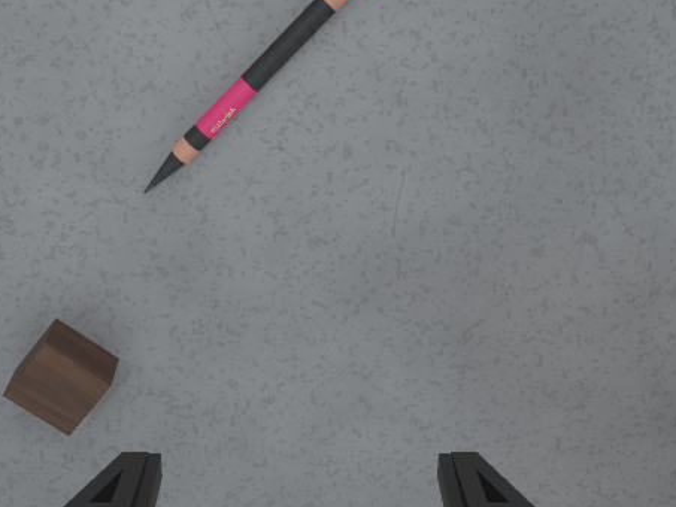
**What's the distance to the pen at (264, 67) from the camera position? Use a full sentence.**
The camera is separated from the pen at (264, 67) by 32.6 centimetres.

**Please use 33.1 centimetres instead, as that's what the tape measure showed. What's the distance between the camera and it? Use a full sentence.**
Measured from the camera, the pen at (264, 67) is 33.1 centimetres away.

